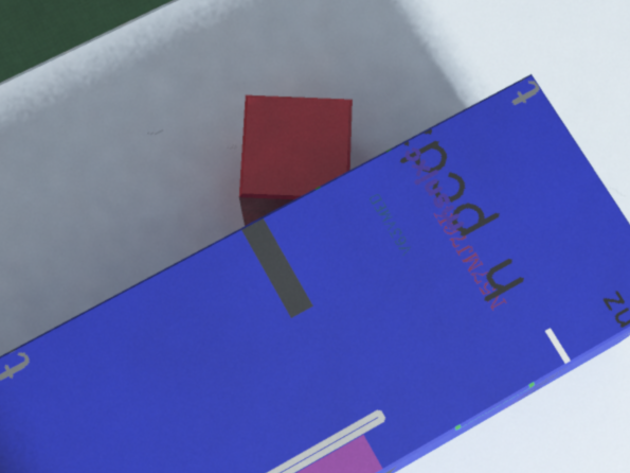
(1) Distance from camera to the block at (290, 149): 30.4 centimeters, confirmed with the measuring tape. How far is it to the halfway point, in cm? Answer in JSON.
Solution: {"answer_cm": 15.2}
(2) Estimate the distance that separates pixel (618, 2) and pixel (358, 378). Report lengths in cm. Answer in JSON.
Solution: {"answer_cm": 15.9}
